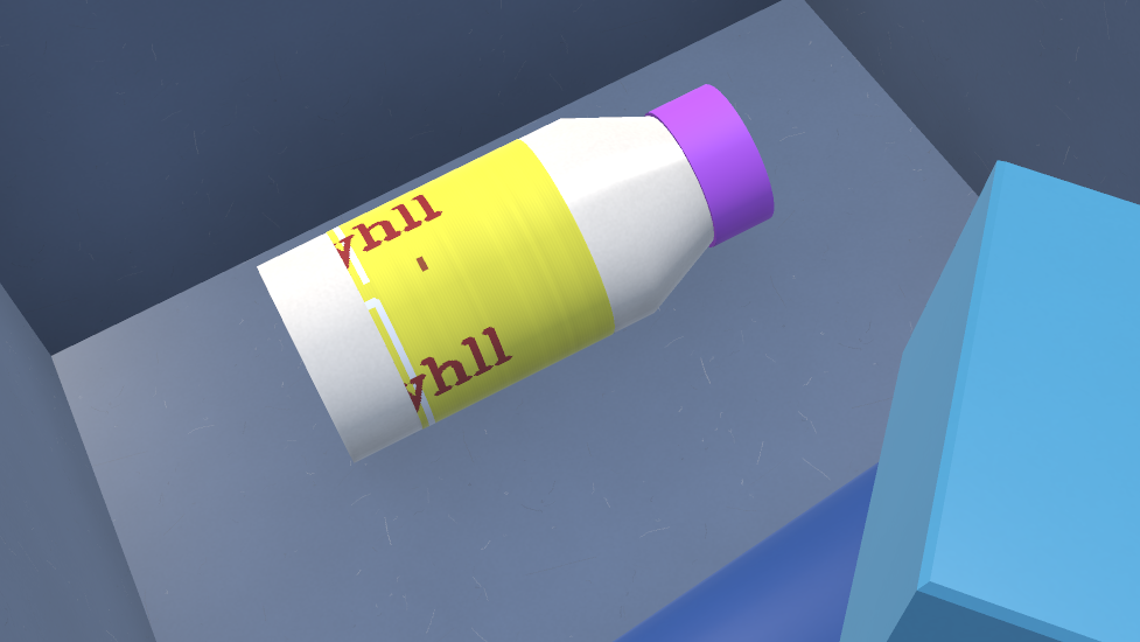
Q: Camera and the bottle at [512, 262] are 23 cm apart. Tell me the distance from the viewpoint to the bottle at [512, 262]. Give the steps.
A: Distance ≈ 23.0 cm (given)
So the depth is 23.0 cm.
